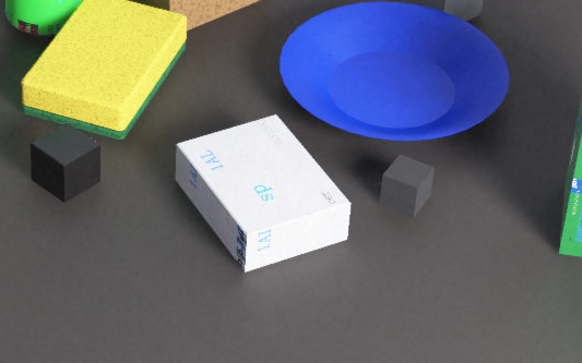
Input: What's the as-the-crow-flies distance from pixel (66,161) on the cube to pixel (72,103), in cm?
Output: 6.8
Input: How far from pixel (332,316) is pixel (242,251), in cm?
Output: 6.4
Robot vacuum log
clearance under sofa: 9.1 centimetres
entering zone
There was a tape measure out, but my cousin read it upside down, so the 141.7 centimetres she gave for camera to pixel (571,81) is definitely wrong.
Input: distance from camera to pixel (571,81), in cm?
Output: 135.9
